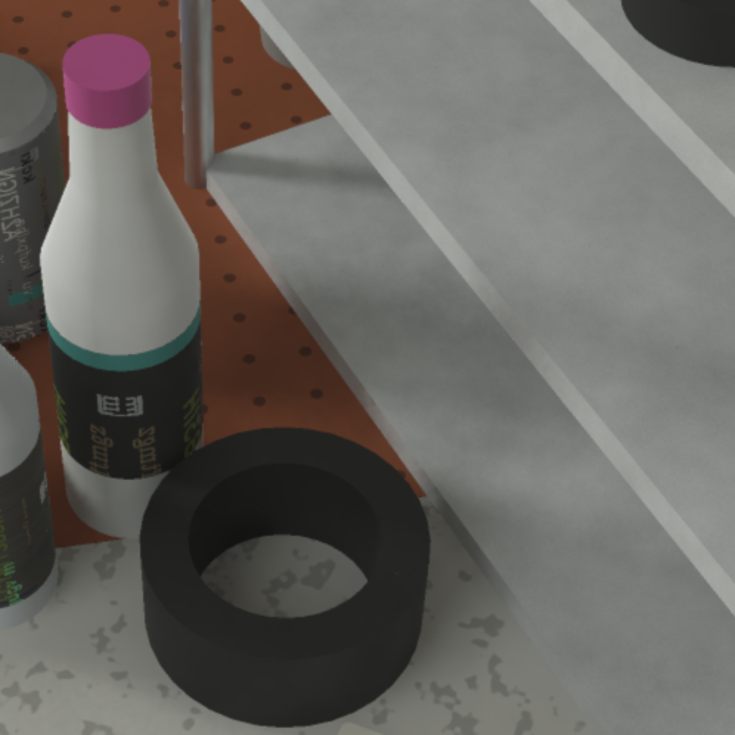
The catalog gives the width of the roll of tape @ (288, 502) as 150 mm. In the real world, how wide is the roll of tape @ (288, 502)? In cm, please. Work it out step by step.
Physical size ≈ 15.0 cm (given)
No estimate is needed, so the answer is 15.0 cm.
